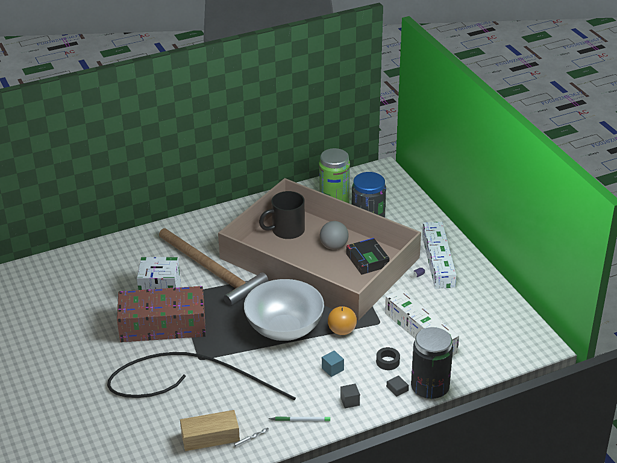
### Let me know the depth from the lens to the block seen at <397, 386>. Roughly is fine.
2.4 meters

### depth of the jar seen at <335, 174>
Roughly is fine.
2.8 meters

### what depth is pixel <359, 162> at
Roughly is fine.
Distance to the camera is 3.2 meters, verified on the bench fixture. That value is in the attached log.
3.2 meters

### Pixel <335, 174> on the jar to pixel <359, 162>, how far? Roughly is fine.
0.4 meters

